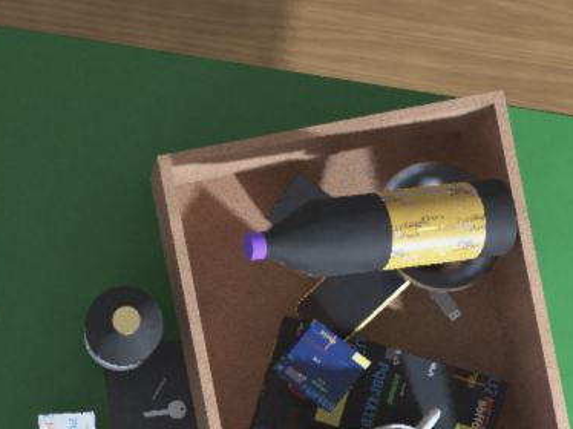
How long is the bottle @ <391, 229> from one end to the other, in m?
0.32 m
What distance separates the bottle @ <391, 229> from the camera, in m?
2.64 m
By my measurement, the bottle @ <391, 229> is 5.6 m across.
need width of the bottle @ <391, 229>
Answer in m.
I think there's been a mix-up: it looks like 0.09 m, not 5.6 m.
